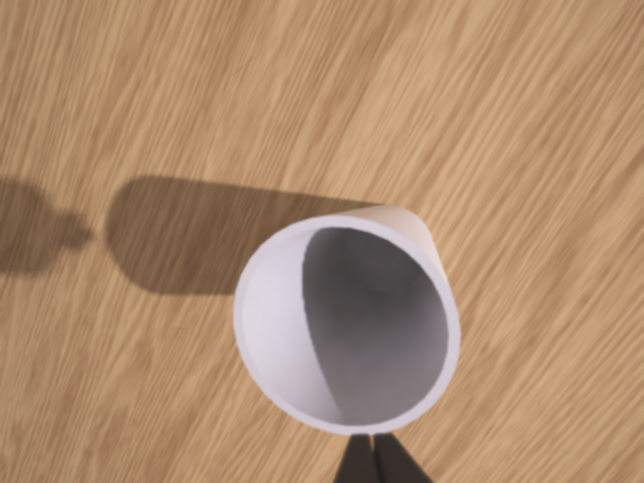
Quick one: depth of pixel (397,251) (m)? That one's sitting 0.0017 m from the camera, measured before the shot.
That 0.0017 m doesn't fit this picture. I'd estimate 0.222 m.
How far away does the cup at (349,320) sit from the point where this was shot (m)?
around 0.195 m
